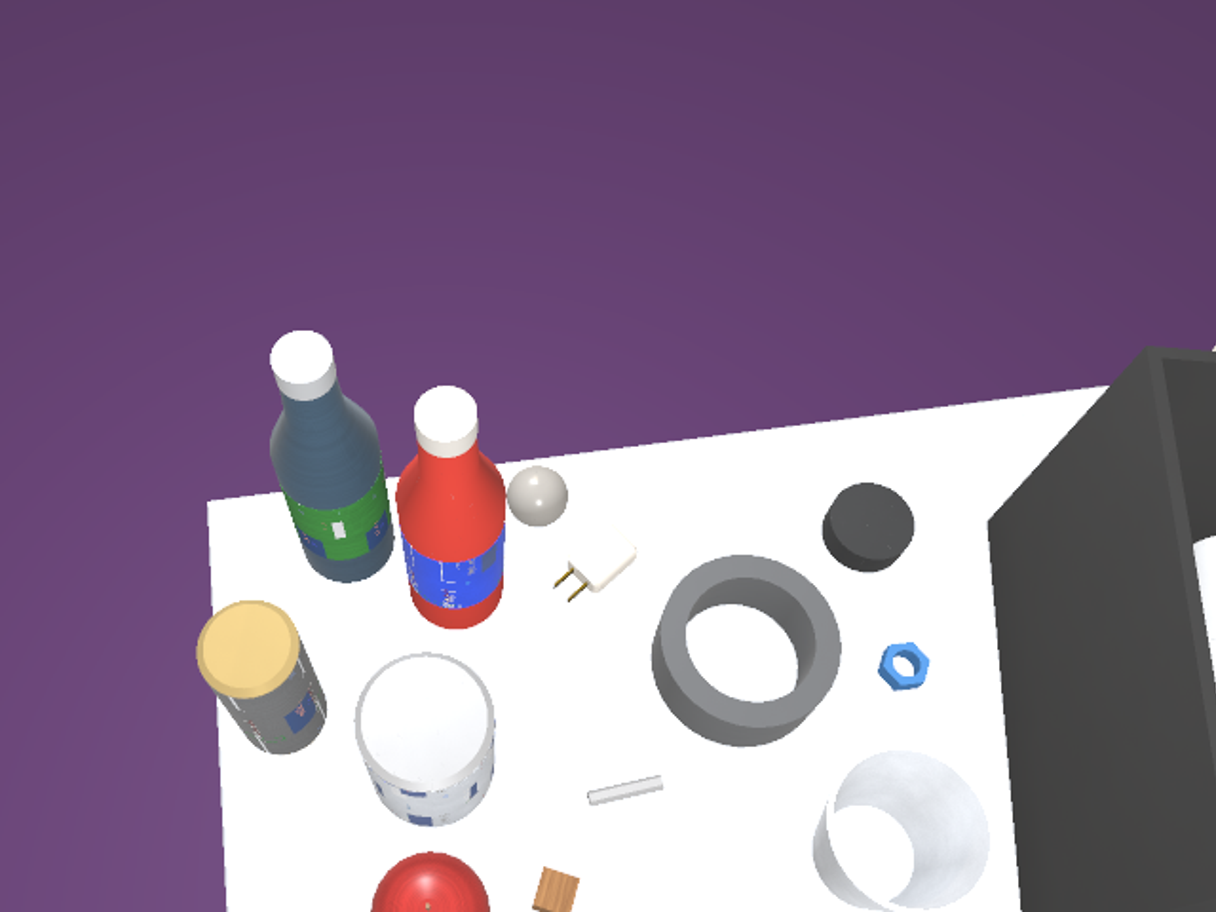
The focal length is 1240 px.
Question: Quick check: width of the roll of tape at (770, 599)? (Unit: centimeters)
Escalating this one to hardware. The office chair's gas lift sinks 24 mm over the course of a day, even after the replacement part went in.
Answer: Just about 10.4cm.

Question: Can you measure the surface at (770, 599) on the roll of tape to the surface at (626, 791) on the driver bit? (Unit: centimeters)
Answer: approx 14.7cm

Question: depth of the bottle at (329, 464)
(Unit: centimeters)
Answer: That's 65.9cm.

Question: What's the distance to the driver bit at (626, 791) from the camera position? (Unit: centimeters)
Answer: 73cm from the camera.

